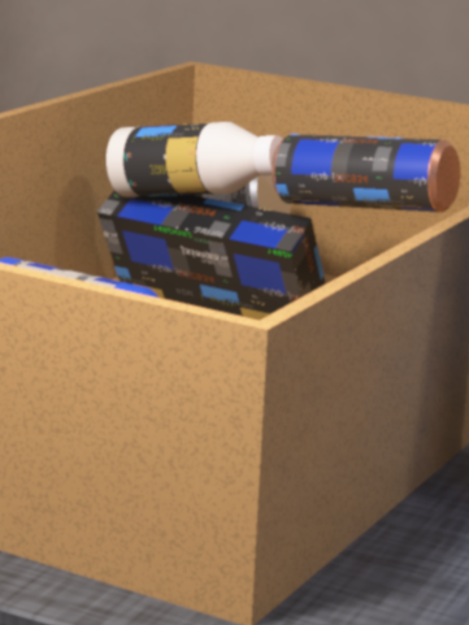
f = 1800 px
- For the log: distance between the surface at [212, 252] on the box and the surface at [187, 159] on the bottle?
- 8 cm
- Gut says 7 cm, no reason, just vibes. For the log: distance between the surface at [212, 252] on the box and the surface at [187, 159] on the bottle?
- 8 cm
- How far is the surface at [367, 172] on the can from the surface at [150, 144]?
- 18 cm
